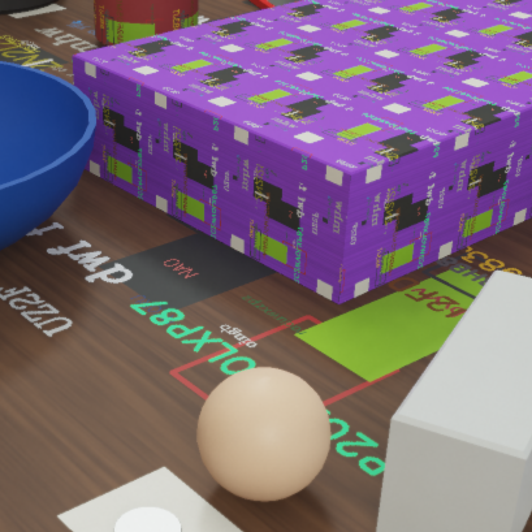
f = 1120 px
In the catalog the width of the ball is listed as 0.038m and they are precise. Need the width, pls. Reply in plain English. The true width of the ball is 0.038m.
